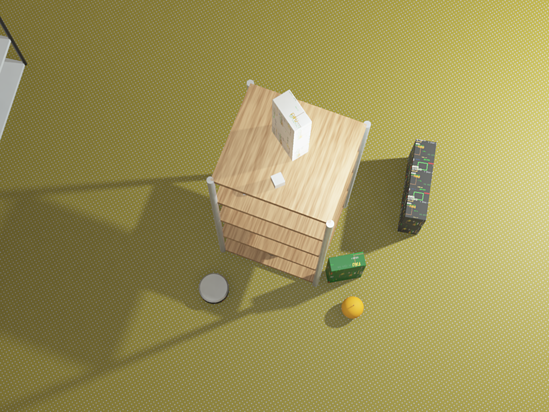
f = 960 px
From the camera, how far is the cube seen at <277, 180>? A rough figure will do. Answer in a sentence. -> The cube seen at <277, 180> sits about 2.1 m away.
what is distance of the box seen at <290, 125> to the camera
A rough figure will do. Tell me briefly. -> Roughly 2 m.
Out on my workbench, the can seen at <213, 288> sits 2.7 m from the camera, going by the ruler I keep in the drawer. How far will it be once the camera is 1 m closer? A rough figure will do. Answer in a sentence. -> That comes to 1.7 m.
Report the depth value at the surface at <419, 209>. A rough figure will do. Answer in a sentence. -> That's 2.6 m.
